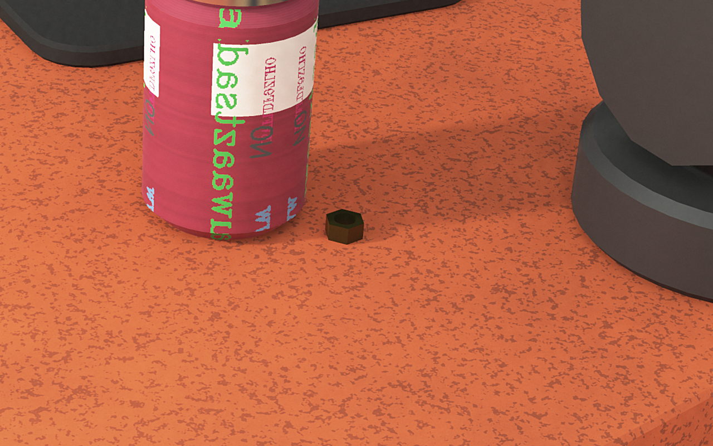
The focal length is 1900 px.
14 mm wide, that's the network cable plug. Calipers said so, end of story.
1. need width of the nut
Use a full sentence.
In reality, the nut is 14 mm wide.
